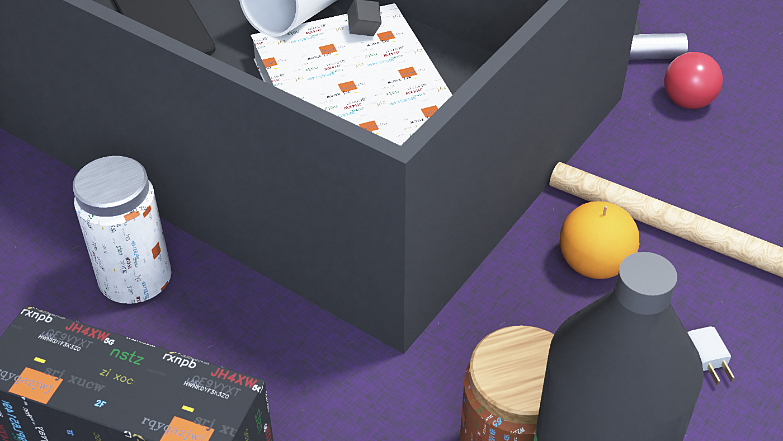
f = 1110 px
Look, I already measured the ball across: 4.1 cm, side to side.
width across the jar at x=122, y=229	4.5 cm
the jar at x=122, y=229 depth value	64.8 cm
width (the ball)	4.1 cm
